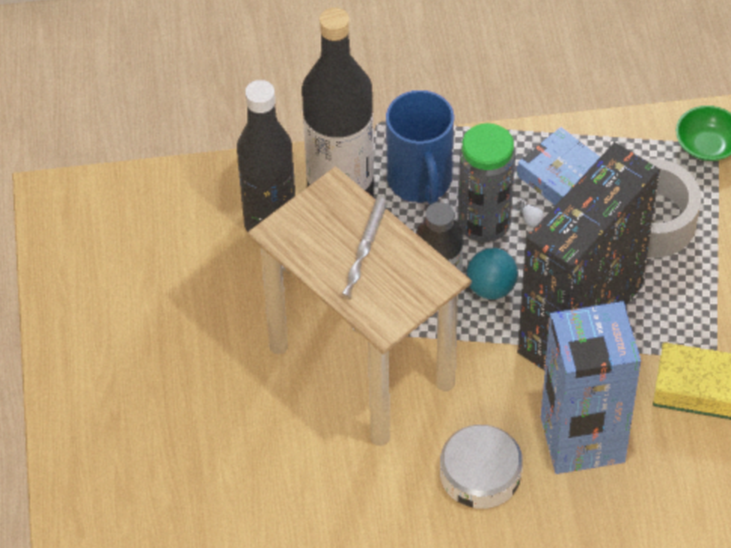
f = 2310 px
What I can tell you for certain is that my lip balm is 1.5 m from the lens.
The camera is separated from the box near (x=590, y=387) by 2.3 m.
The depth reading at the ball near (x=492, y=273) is 2.5 m.
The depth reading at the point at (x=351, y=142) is 2.5 m.
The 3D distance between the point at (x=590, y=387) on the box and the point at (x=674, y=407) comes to 0.2 m.
